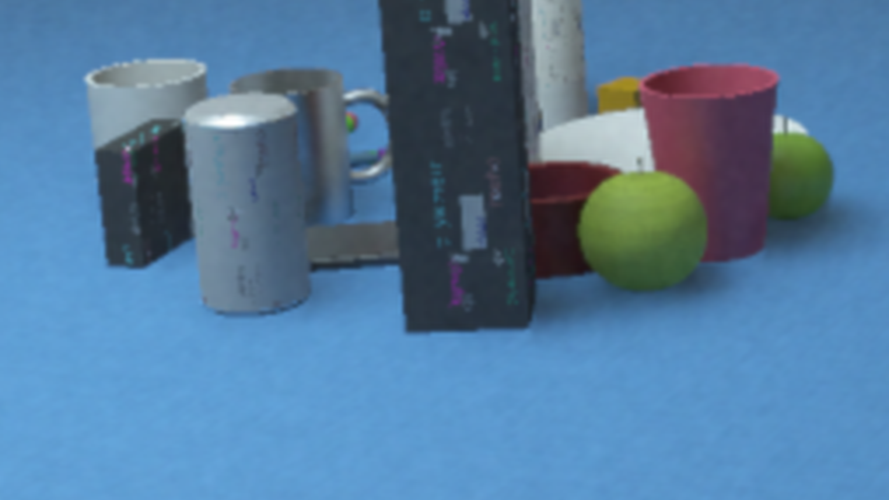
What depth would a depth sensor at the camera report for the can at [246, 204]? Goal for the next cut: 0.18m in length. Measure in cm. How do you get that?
Physical size: about 13.2 cm
Opposite edges: (237, 95), (258, 317)
Size in the image = sqrt((258 - 237)^2 + (317 - 95)^2) = 223 px
Focal length: about 2780 px
Distance from the camera = focal length * physical size / size in the image = 2780 * 13.2 / 223 = 164.6 cm
